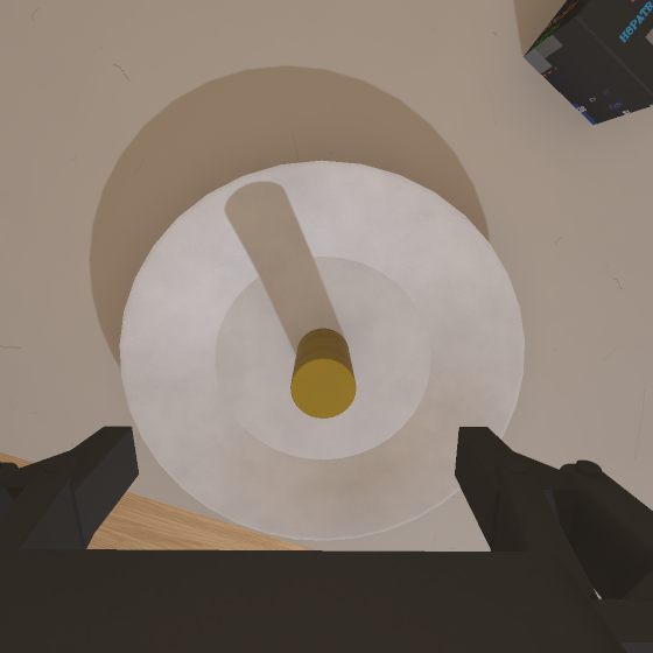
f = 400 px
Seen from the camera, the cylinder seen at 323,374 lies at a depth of 21.4 cm.
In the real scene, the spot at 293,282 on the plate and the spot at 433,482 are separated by 17 cm, point to point.
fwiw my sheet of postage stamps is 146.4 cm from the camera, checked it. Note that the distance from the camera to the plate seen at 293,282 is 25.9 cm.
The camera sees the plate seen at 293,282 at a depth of 25.9 cm.
